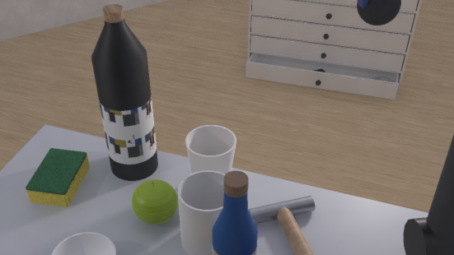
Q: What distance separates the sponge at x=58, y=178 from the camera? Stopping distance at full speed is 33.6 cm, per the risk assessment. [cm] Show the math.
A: Real size ≈ 7.9 cm
Endpoints: (38, 166), (77, 187)
Apparent size = √((77 − 38)² + (187 − 166)²) = 44 px
Focal length ≈ 560 px
Depth = focal length × real size ÷ apparent size = 560 × 7.9 ÷ 44 = 100.5 cm
